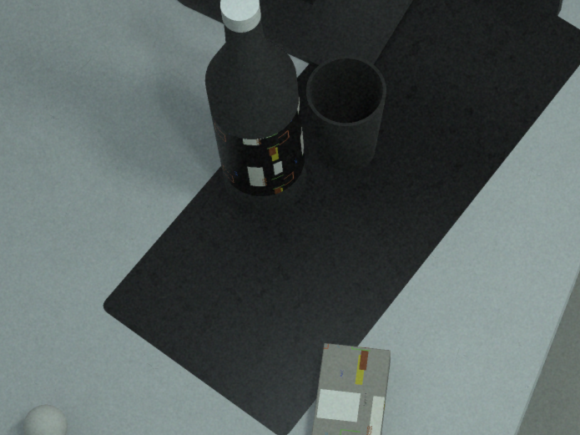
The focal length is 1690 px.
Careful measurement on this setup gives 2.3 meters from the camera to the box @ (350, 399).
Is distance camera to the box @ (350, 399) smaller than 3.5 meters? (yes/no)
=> Yes.
